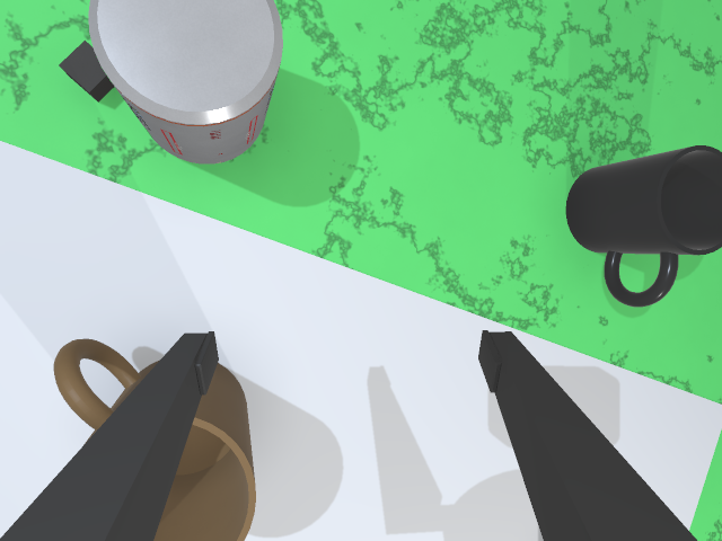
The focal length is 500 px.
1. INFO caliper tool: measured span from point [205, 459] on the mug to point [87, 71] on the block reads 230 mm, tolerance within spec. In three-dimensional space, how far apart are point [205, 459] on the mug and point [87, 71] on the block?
230 mm.
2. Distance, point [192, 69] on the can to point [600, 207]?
266 mm.
